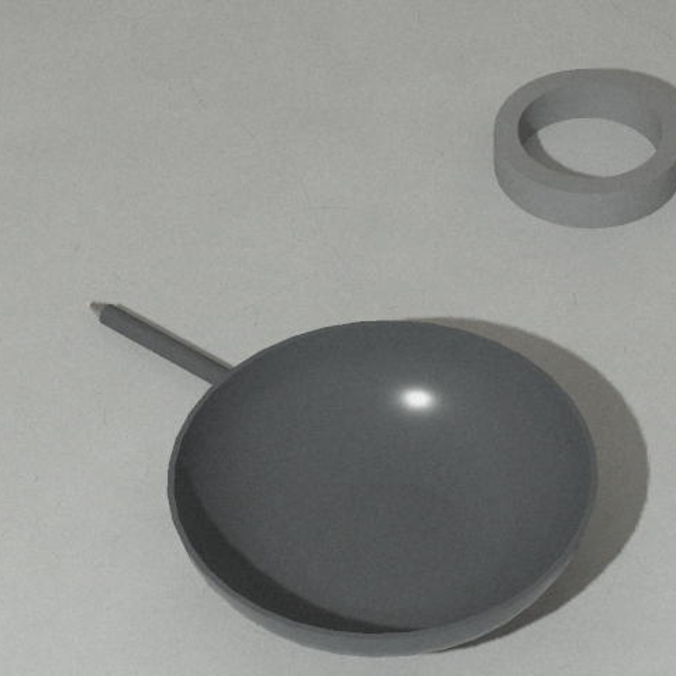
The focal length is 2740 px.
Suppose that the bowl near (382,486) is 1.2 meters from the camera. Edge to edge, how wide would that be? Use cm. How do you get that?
Distance ≈ 120.0 cm, as given
Opposite edges: (168, 488), (596, 488)
Apparent size = 596 − 168 = 428 px
Real size = distance × apparent size / focal length = 120.0 × 428 / 2740 = 18.7 cm
